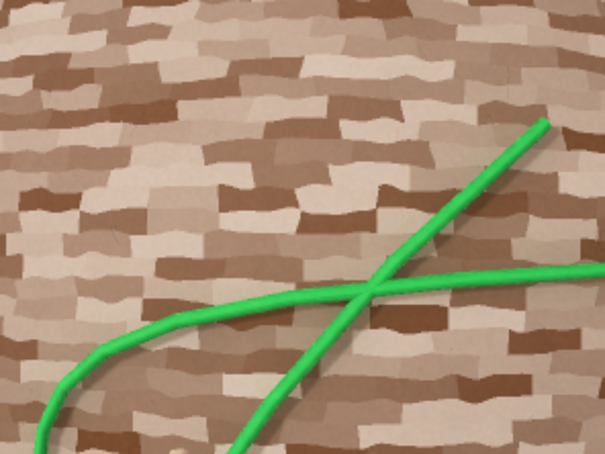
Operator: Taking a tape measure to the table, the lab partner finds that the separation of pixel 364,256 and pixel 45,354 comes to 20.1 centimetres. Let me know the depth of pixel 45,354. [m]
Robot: 0.323 metres
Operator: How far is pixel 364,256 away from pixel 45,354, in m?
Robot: 0.201 metres
